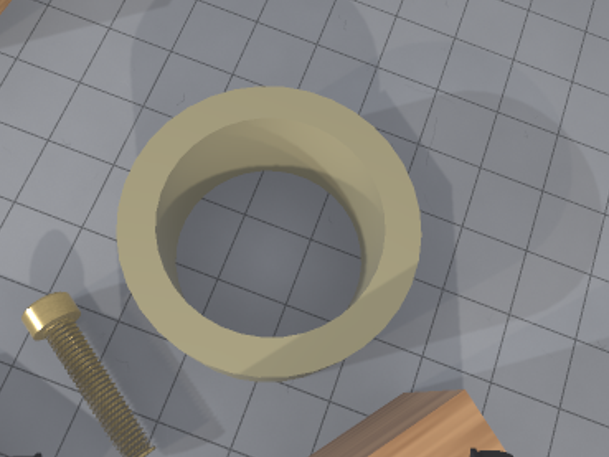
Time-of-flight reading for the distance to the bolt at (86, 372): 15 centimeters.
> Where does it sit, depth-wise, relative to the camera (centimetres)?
15 centimeters
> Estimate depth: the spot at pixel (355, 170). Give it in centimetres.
15 centimeters
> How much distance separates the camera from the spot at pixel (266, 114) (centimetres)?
15 centimeters
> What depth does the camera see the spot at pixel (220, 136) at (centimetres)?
15 centimeters
